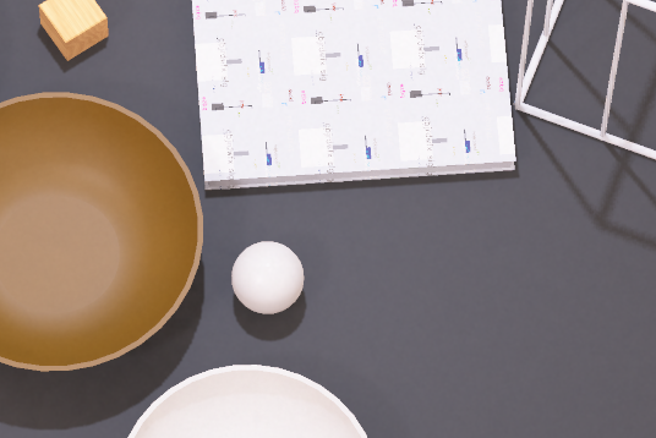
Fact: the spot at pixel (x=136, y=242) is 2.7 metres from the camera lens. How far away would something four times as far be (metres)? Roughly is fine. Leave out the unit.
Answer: 10.8
